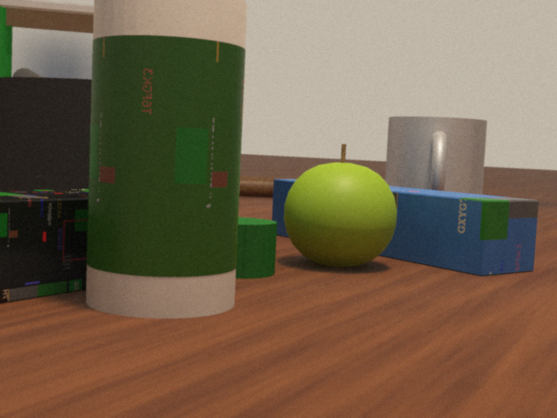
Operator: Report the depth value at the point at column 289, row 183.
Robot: It's 53.2 cm away.
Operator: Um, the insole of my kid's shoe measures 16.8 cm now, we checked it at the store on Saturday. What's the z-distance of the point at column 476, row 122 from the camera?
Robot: Around 56.7 cm.
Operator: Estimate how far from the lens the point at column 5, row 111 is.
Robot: Around 42.4 cm.
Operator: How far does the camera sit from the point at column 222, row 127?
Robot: 27.7 cm from the camera.
